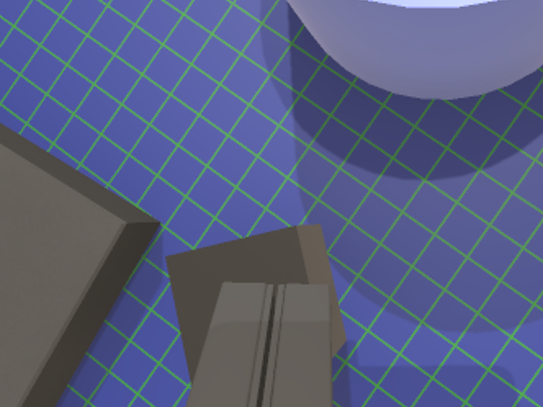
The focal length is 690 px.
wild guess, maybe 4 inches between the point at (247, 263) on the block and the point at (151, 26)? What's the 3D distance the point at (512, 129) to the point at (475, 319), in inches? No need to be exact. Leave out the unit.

2

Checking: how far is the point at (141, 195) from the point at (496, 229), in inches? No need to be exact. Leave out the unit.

4

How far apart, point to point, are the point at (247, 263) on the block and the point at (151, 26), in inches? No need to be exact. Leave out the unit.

3

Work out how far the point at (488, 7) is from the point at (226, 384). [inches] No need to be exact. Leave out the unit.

3

